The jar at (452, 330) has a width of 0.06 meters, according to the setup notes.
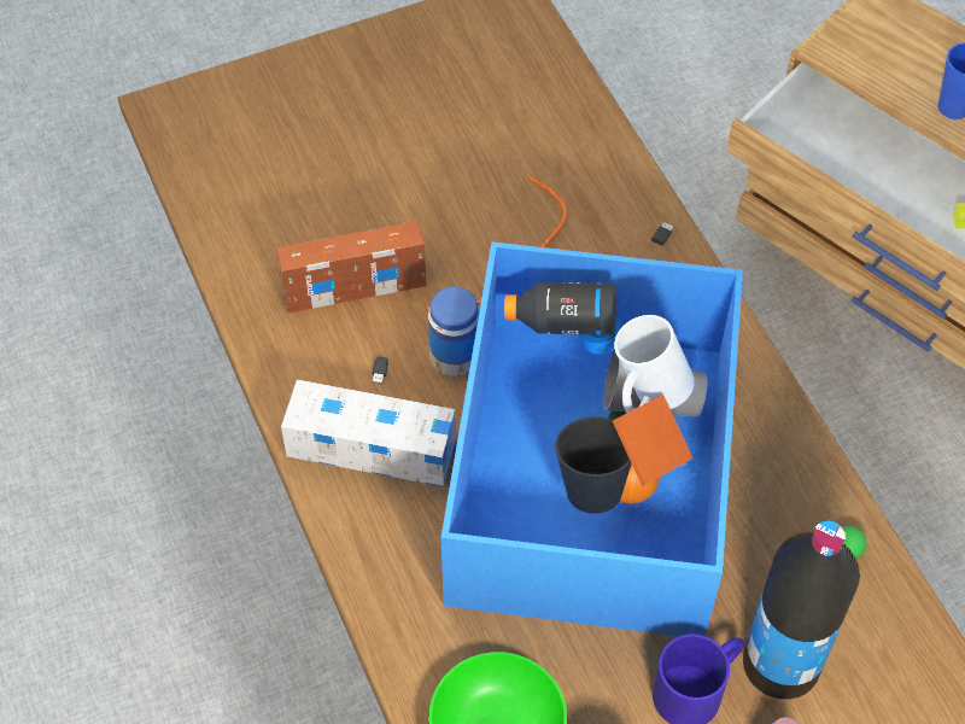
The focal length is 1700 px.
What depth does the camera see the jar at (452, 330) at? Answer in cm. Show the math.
Real span ≈ 6.0 cm (from the question)
Edges: (428, 327), (475, 335)
Span in the image = √((475 - 428)² + (335 - 327)²) = 48 px
Depth = focal length · real span / span in the image = 1700 · 6.0 / 48 = 212.5 cm
